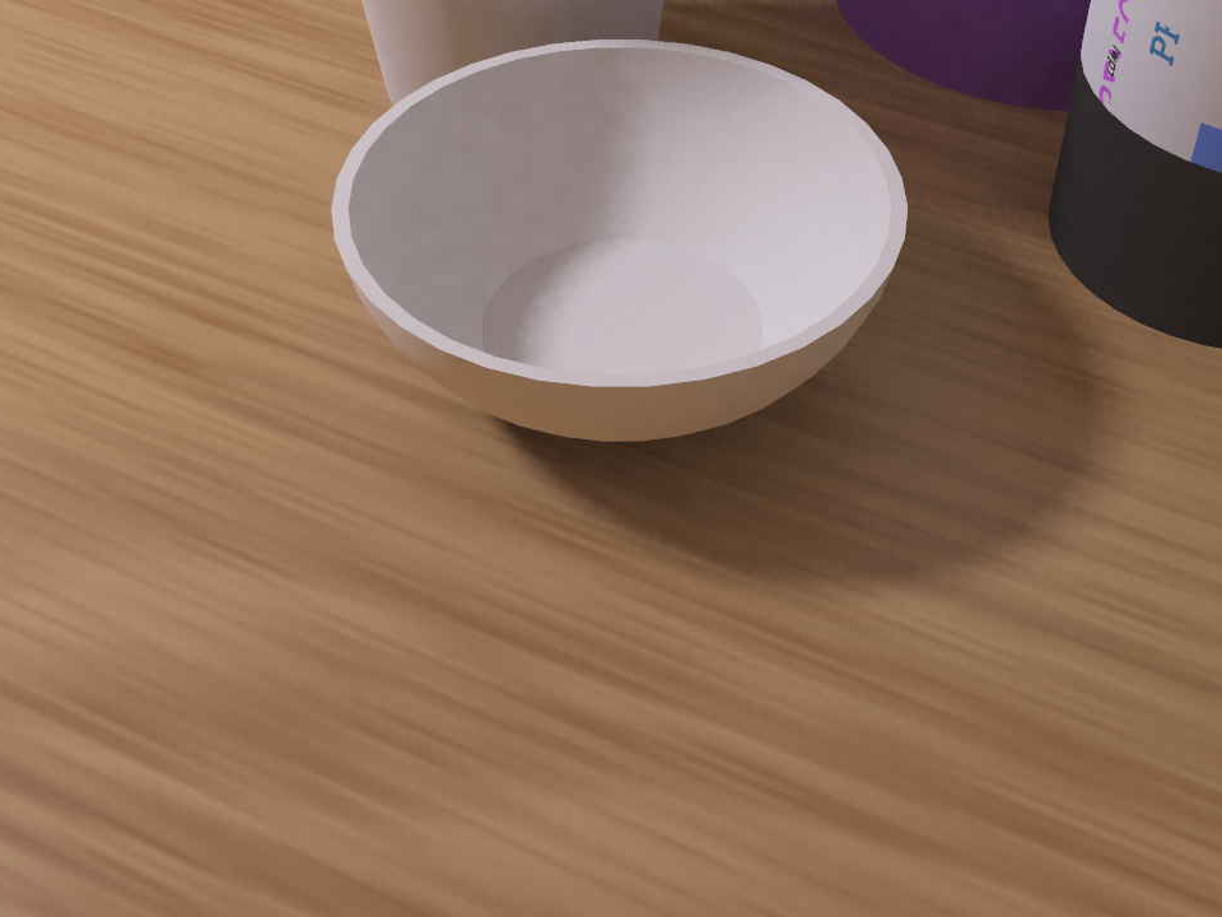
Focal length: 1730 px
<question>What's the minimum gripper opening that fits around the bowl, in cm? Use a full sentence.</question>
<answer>The width of the bowl is 10.1 centimeters.</answer>
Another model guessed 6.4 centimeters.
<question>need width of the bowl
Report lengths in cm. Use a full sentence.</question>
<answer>Width-wise, the bowl comes in at 10.1 centimeters.</answer>
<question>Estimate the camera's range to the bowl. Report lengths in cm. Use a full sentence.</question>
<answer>The camera is separated from the bowl by 35.8 centimeters.</answer>
